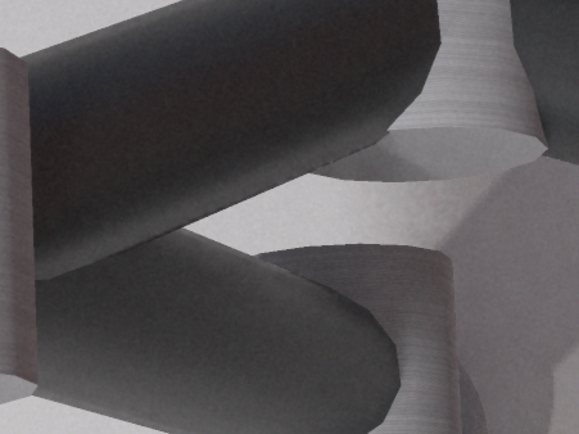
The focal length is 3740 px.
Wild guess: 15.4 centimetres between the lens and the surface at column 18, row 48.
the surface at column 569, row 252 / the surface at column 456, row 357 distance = 16.1 centimetres
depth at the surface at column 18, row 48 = 120.4 centimetres
